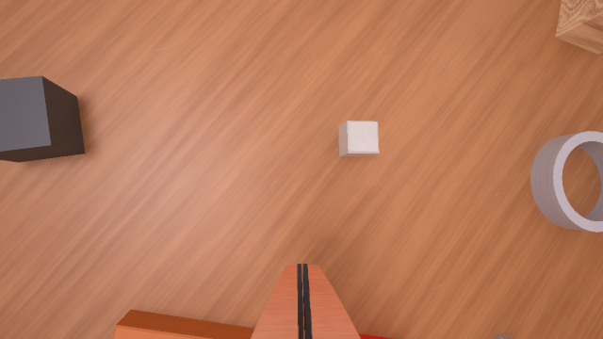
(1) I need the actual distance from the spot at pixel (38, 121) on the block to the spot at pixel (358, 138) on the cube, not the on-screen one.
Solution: Looks like 22 cm.
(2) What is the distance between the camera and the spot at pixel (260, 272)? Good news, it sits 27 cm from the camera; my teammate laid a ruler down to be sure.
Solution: That's 27 cm.
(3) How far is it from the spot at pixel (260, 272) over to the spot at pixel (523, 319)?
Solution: It comes to 26 cm.
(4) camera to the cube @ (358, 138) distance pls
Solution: 27 cm from the camera.
